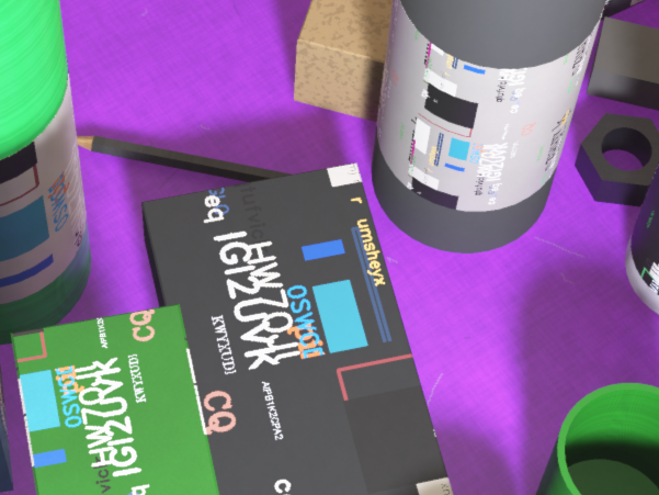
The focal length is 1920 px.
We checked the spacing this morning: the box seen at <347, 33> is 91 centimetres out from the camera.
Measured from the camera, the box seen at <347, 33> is 91 centimetres away.
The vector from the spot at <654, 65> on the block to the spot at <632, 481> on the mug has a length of 21.5 centimetres.
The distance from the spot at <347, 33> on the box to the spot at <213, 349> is 17.1 centimetres.
